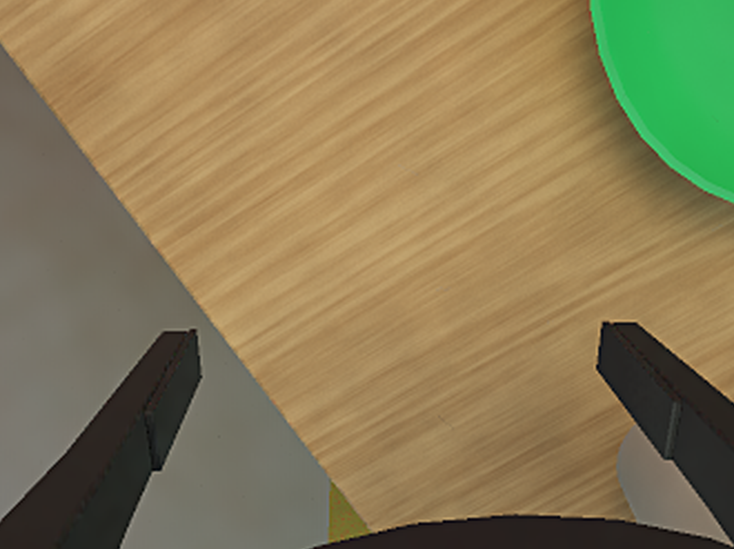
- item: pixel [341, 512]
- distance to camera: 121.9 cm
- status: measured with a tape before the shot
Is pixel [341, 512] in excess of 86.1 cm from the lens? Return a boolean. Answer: True
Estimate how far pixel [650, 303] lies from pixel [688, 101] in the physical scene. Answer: 8.4 cm.
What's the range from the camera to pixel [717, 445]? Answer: 10.2 cm.
